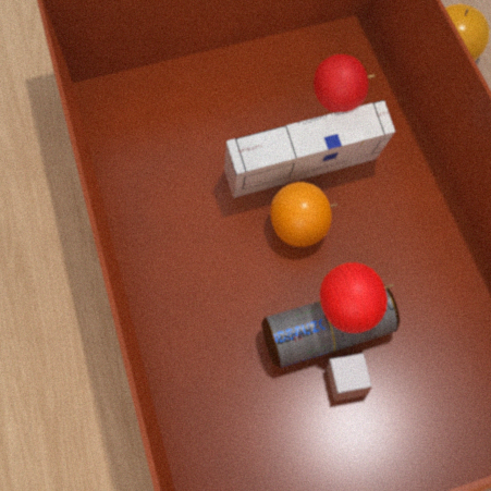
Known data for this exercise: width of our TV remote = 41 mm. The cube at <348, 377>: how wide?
Around 39 mm, I'd say.
